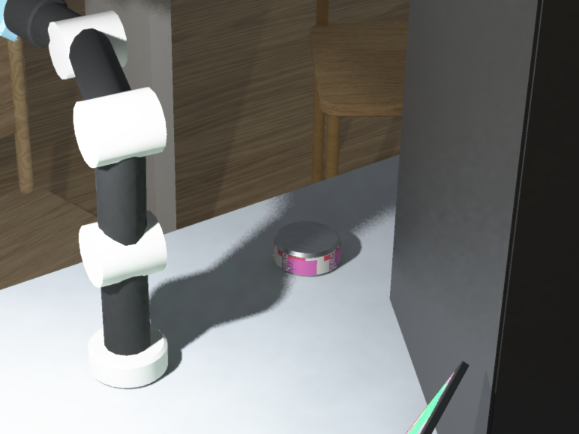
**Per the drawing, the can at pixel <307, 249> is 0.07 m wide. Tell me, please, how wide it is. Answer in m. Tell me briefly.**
0.07 m

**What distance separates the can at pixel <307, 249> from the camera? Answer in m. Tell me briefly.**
That's 1.67 m.

